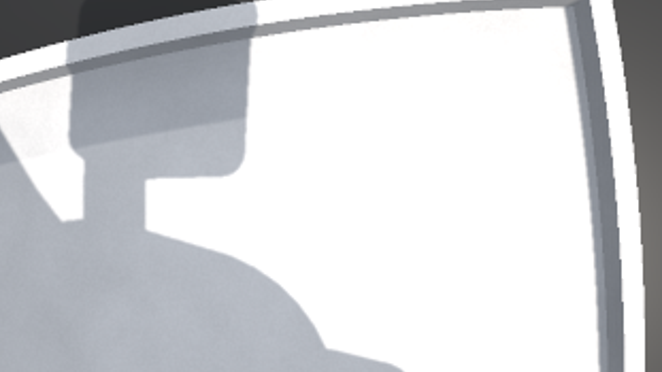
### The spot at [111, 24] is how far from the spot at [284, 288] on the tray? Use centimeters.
7.8 cm.

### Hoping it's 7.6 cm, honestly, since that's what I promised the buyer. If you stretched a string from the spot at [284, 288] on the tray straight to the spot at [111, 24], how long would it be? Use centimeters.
7.8 cm.

